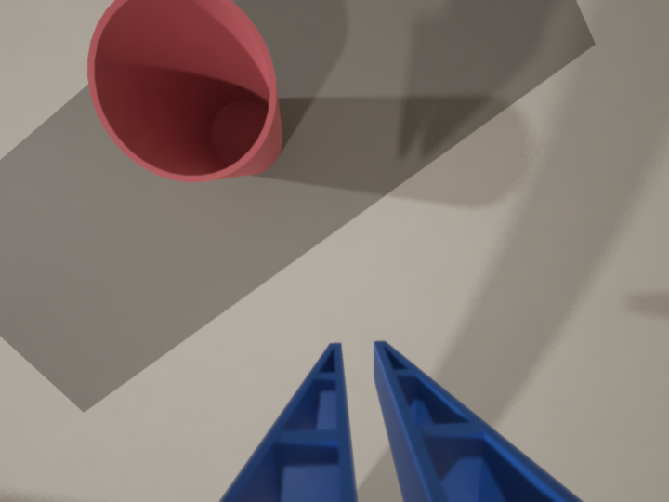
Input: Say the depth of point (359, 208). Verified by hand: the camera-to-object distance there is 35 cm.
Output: The stated value is 35 cm.
